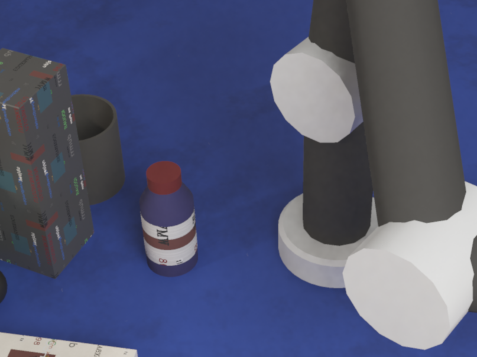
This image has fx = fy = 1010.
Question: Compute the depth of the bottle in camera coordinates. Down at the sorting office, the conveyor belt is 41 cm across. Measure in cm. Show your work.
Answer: Physical size ≈ 4.6 cm
Edges: (142, 221), (194, 216)
Apparent size = √((194 − 142)² + (221 − 216)²) = 52 px
Depth = focal length × physical size / apparent size = 1010 × 4.6 / 52 = 89.3 cm
